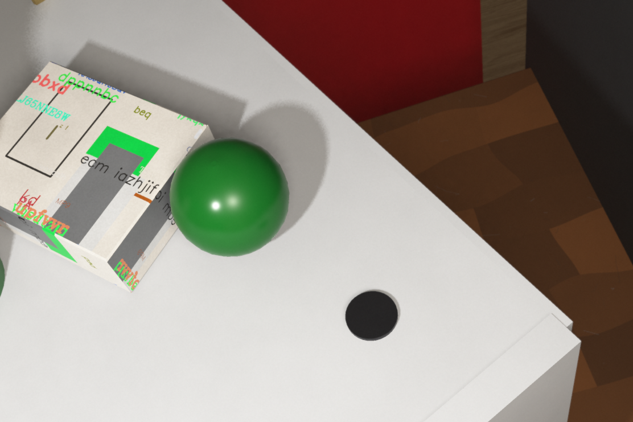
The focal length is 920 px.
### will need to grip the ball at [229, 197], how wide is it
The span of the ball at [229, 197] from edge to edge is 45mm.

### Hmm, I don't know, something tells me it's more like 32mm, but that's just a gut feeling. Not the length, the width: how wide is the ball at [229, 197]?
The width across the ball at [229, 197] works out to 45mm.

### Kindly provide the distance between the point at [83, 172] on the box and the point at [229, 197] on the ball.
Between the point at [83, 172] on the box and the point at [229, 197] on the ball, the distance is 73mm.

